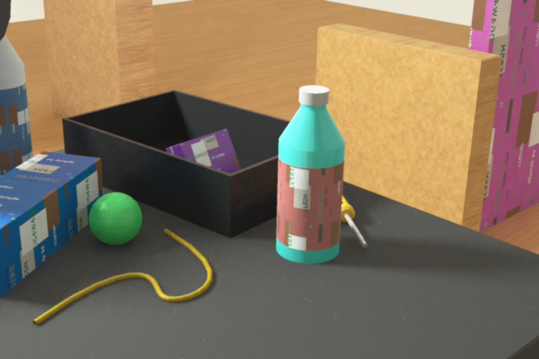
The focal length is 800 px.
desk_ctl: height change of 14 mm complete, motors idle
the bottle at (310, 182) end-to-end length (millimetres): 186
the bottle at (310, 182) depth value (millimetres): 802
